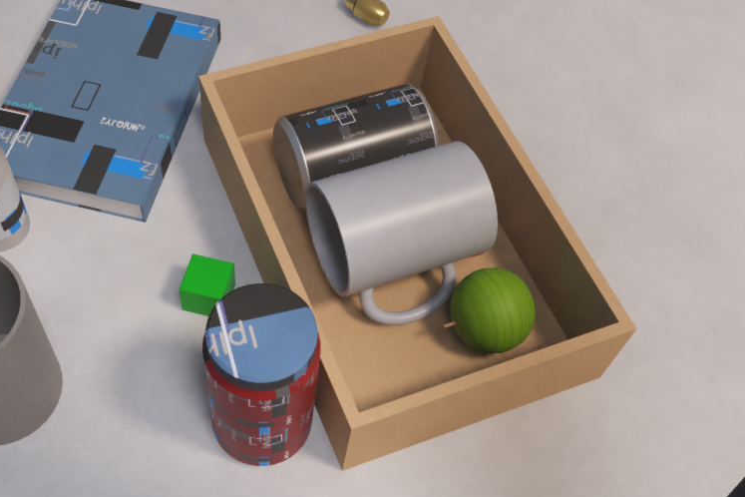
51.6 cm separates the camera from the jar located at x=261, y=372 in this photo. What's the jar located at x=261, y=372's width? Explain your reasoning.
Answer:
Distance ≈ 51.6 cm (your figure)
Opposite edges: (205, 374), (317, 374)
Size in pixels = 317 - 205 = 112 px
Focal length ≈ 910 px
Physical size = distance * size in pixels / focal length = 51.6 * 112 / 910 = 6.4 cm
